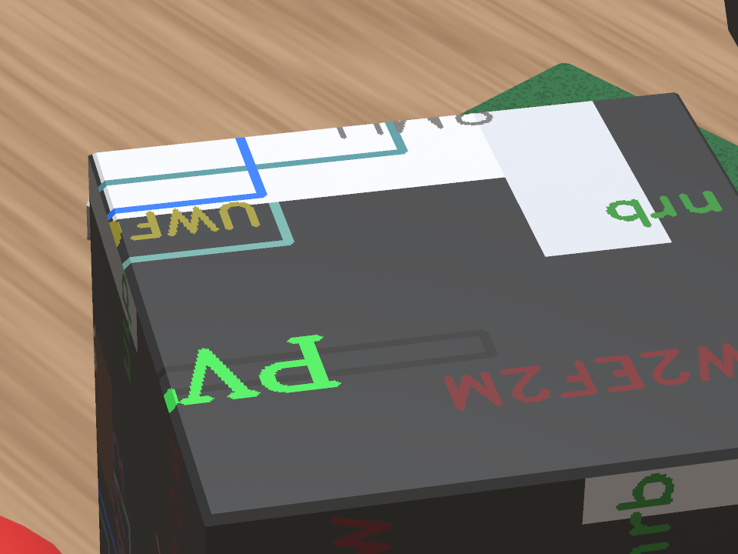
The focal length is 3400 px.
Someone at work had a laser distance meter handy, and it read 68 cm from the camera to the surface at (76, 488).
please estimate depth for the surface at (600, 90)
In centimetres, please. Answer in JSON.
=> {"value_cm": 73.4}
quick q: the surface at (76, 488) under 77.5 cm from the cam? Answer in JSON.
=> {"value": true}
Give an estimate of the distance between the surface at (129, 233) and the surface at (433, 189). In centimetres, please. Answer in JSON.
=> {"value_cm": 3.4}
